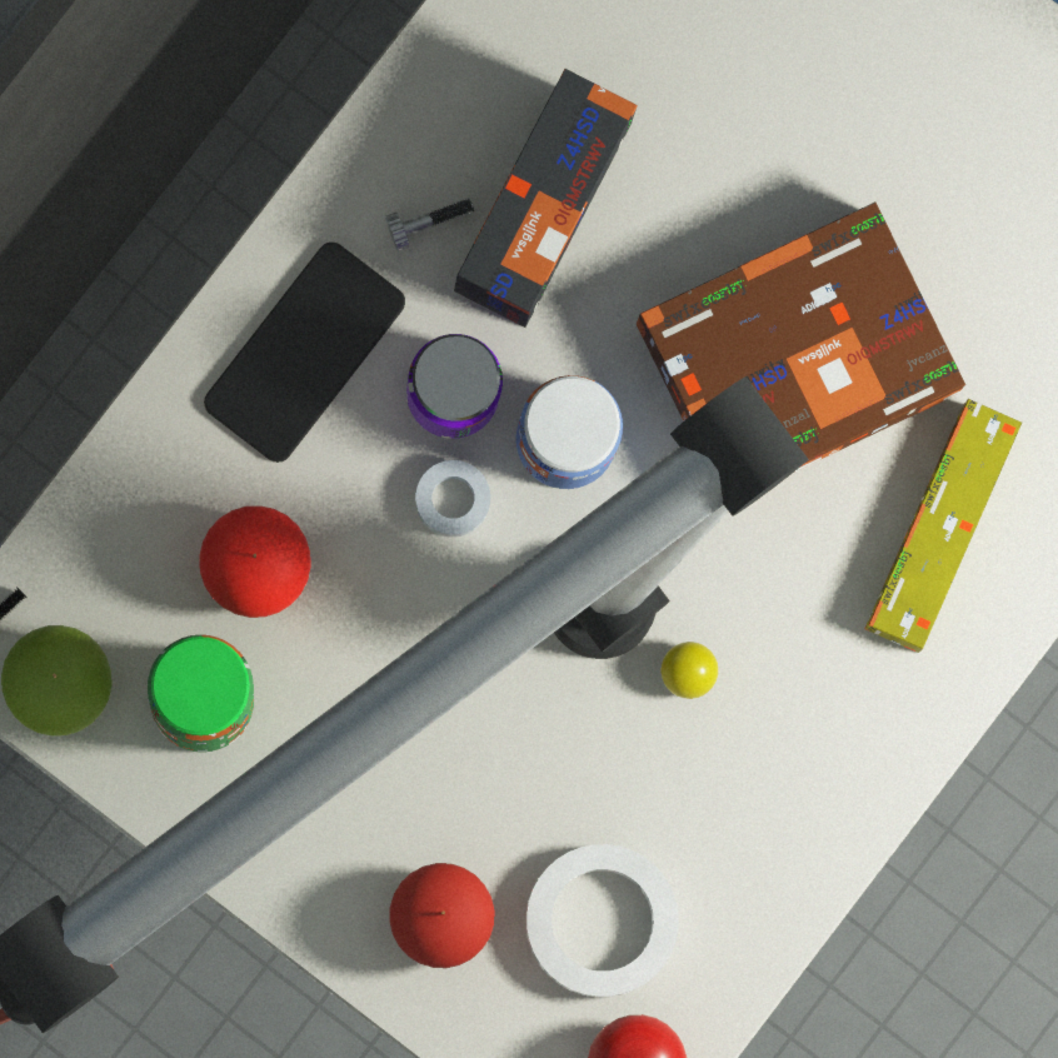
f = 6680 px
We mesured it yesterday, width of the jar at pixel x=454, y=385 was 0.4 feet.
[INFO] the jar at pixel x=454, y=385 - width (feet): 0.4
